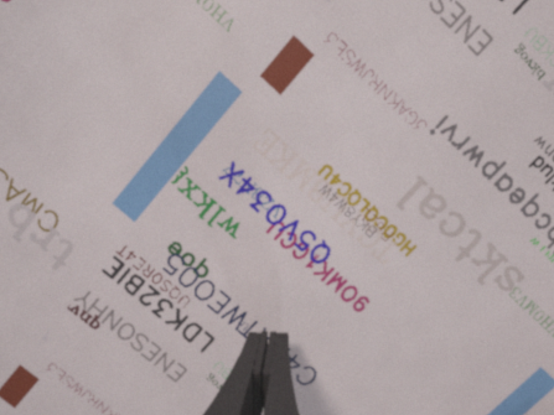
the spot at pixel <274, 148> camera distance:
14.1cm.
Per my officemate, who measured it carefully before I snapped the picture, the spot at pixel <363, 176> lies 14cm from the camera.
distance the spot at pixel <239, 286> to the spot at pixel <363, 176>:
5.7cm.
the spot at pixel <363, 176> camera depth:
14cm.
